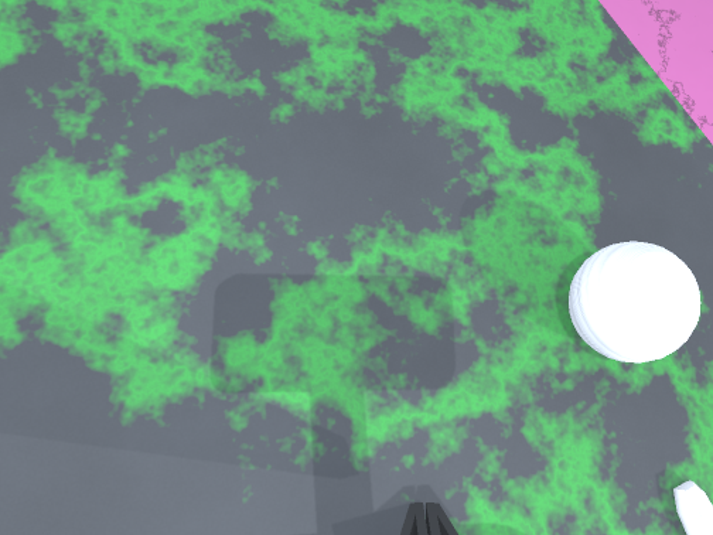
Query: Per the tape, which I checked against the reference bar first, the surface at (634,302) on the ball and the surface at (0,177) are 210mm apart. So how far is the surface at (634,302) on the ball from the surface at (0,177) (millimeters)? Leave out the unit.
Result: 210
